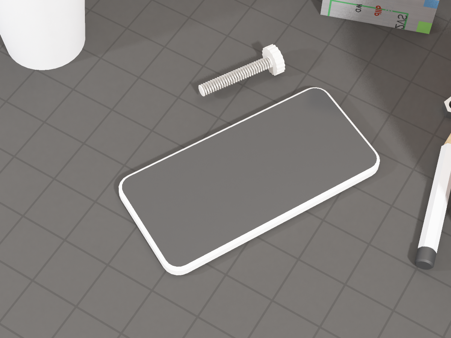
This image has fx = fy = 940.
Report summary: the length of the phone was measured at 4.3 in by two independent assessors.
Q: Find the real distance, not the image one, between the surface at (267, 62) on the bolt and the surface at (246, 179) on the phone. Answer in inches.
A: 2.5 in
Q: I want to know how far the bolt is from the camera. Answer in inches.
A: 17.3 in
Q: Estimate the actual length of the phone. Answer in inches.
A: 4.3 in
